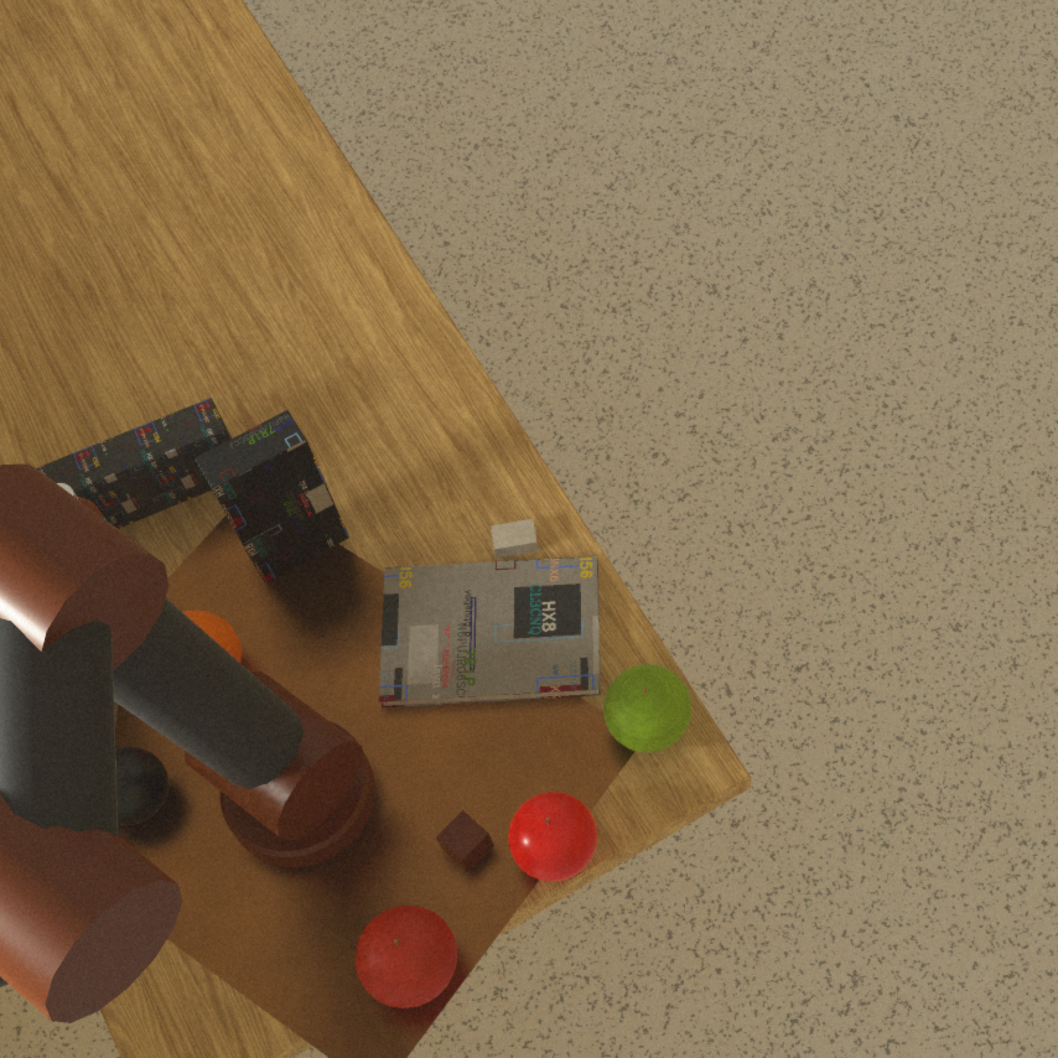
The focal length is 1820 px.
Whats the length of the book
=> ~19 cm.
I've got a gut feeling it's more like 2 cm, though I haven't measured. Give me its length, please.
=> ~19 cm.
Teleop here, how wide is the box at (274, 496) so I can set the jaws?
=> ~9 cm.
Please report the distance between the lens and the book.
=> ~164 cm.
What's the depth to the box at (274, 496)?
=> ~158 cm.
